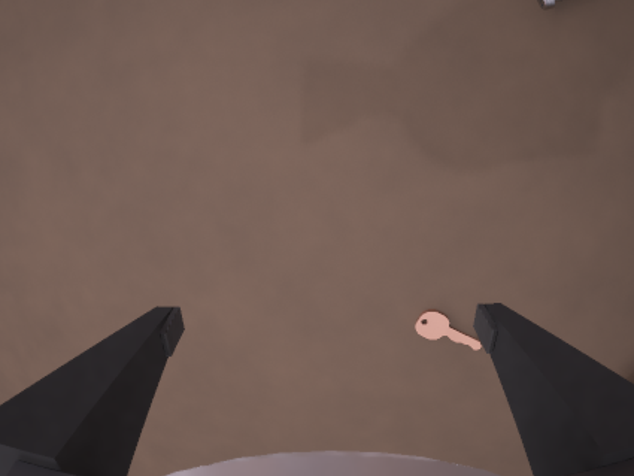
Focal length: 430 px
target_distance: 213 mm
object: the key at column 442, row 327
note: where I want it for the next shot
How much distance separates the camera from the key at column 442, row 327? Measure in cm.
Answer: 24.3 cm.
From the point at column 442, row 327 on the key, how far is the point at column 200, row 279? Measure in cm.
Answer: 15.4 cm.
